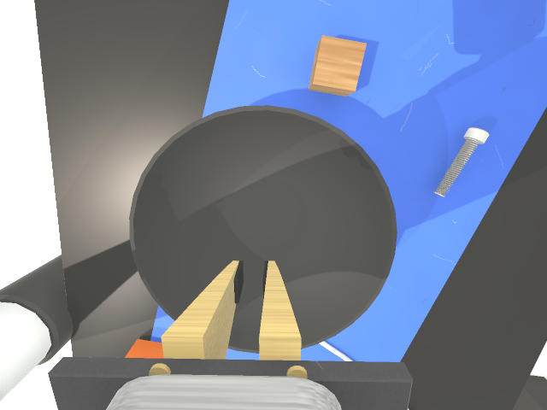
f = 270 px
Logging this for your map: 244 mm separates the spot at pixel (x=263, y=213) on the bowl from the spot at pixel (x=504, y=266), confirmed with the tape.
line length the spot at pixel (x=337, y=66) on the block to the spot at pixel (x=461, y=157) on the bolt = 132 mm
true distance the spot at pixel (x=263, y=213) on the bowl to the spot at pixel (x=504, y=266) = 244 mm
